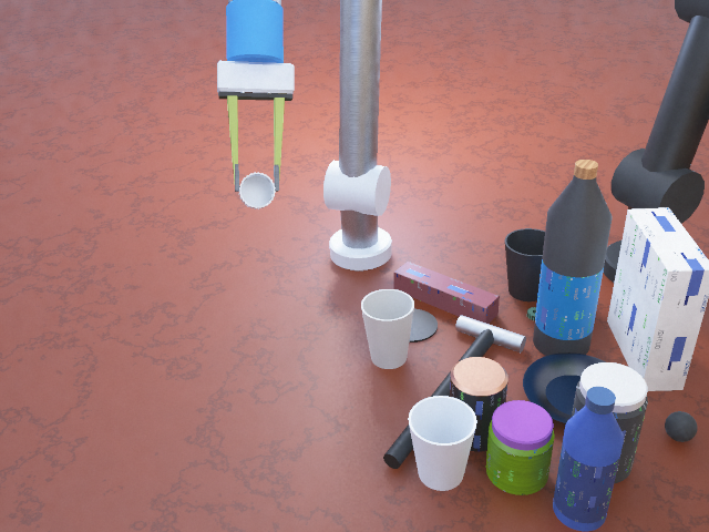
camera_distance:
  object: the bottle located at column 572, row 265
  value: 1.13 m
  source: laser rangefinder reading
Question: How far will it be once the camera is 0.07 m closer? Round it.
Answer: It works out to 1.06 m.

